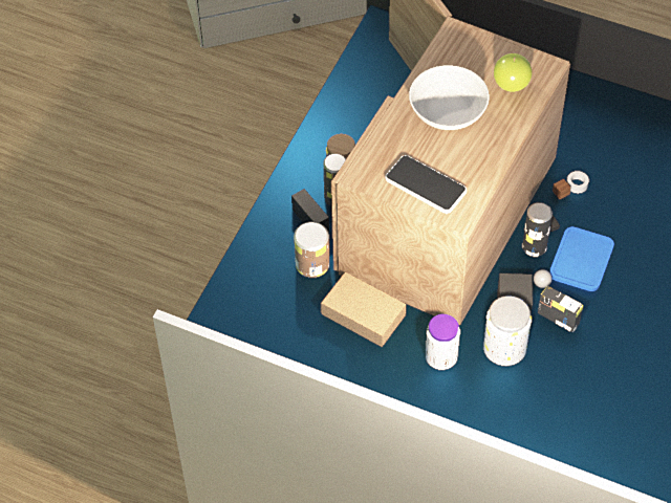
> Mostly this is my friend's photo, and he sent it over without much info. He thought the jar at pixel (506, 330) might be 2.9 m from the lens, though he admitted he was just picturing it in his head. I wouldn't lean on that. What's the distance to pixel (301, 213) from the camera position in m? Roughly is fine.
It's 3.6 m away.
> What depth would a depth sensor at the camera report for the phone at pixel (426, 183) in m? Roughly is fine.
The phone at pixel (426, 183) sits about 3.3 m away.
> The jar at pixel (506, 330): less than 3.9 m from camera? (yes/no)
Yes.
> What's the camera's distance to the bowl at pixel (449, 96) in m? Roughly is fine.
Roughly 3.4 m from the viewpoint.
